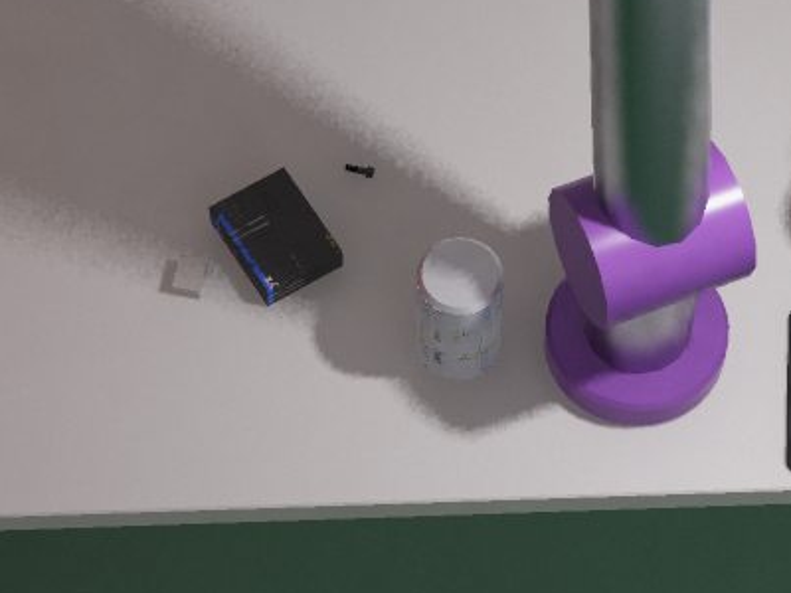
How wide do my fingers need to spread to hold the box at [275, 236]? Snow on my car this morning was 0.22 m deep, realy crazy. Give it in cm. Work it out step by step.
Distance ≈ 240.6 cm
Edge pixels: (237, 261), (313, 211)
Apparent size = √((313 − 237)² + (261 − 211)²) = 91 px
Focal length ≈ 3030 px
Real size = distance × apparent size ÷ focal length = 240.6 × 91 ÷ 3030 = 7.2 cm
